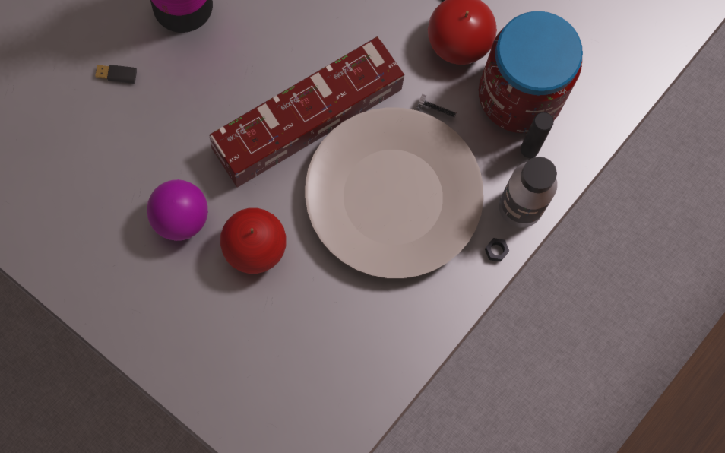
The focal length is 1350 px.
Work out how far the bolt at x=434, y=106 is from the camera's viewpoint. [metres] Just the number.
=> 1.31
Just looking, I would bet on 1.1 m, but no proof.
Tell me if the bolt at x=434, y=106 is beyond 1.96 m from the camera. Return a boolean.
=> false
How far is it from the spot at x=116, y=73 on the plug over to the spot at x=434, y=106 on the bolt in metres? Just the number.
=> 0.31
